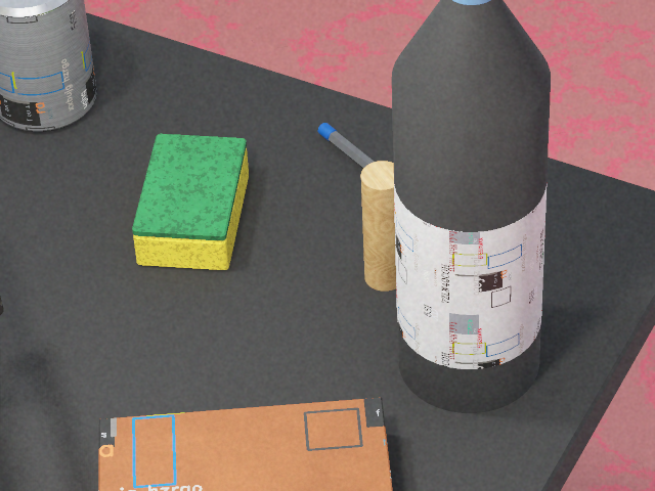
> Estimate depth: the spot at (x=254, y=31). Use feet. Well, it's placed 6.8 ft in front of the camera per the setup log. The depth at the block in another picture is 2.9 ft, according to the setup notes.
6.8 ft
